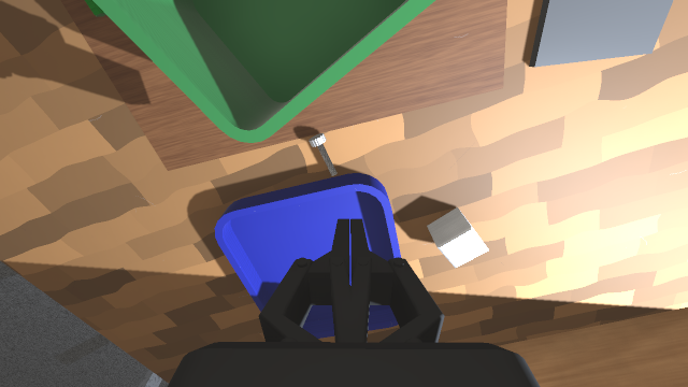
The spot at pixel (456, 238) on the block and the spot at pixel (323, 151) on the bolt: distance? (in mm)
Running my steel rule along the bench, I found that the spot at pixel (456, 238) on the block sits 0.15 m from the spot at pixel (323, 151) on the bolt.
From what you told me, 150 mm.
